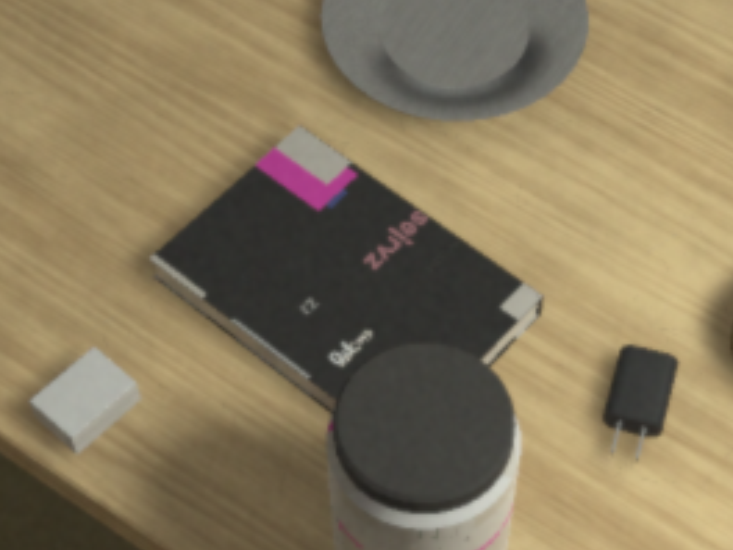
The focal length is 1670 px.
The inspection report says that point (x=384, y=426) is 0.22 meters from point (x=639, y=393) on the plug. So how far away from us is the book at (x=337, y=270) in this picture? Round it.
The book at (x=337, y=270) sits 1.01 meters from the camera.

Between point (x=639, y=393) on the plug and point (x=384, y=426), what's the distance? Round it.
The straight-line distance between point (x=639, y=393) on the plug and point (x=384, y=426) is 0.22 meters.

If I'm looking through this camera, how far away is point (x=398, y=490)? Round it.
Along the camera's viewing axis, point (x=398, y=490) is 0.78 meters out.

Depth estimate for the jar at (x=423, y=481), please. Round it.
The jar at (x=423, y=481) sits 0.78 meters from the camera.

